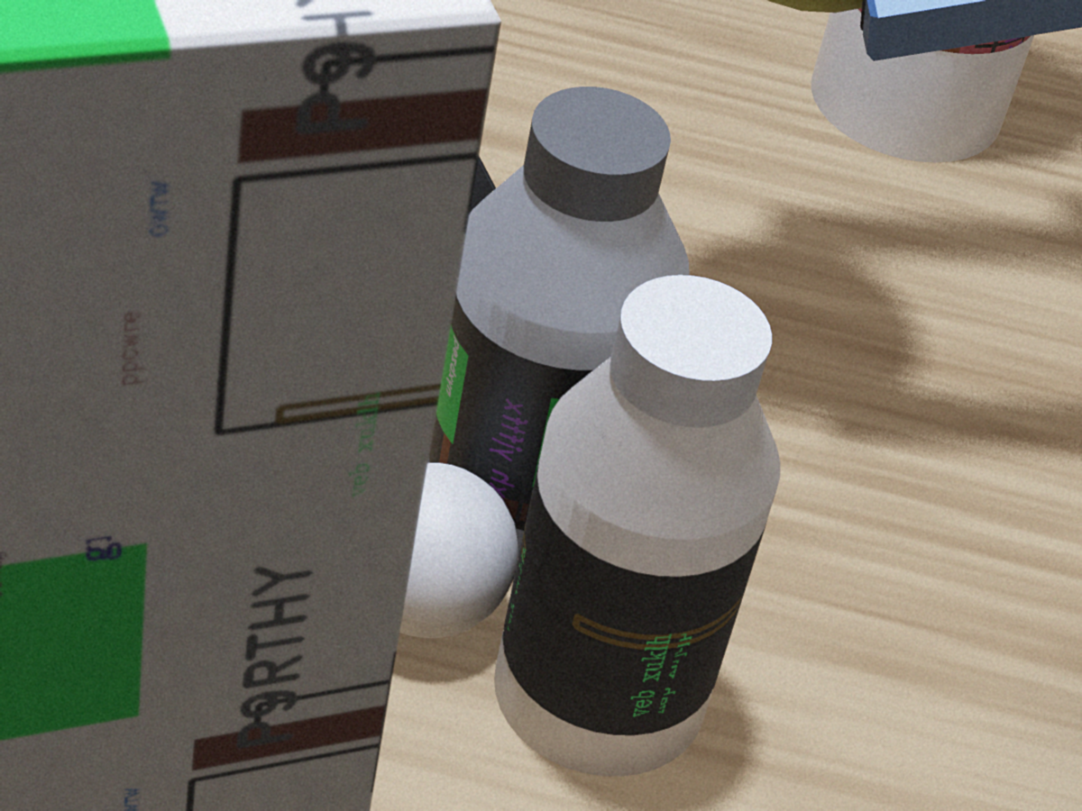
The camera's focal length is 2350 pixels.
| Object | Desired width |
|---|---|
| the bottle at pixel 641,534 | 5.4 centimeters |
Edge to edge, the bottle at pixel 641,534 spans 4.8 centimeters.
